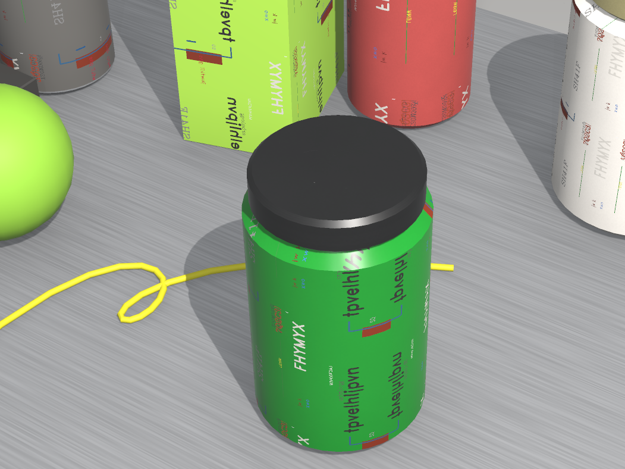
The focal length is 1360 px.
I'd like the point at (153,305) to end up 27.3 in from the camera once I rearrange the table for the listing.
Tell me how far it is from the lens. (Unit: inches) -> 25 in
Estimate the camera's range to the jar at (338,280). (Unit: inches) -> 19.7 in
